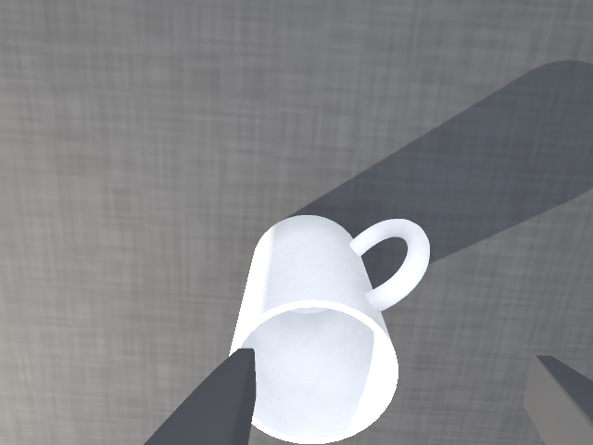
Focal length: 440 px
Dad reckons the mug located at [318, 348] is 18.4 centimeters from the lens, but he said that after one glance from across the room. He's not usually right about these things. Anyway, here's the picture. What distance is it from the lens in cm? Somewhere near 25.3 centimeters.
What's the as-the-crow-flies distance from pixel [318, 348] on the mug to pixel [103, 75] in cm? Around 19.8 centimeters, point to point.
